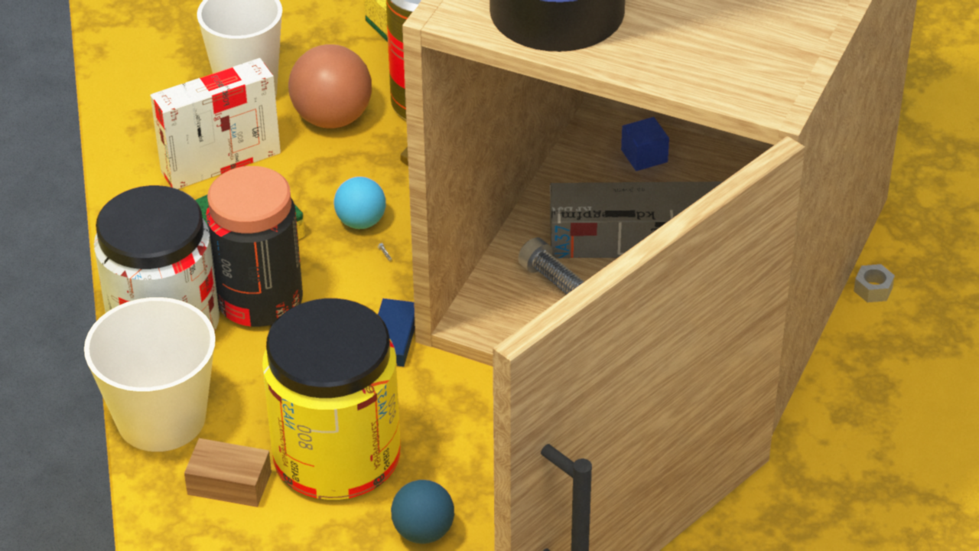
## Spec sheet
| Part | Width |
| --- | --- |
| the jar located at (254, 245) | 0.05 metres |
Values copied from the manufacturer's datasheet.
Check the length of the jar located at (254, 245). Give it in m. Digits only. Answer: 0.1
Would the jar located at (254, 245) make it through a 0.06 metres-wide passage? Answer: yes
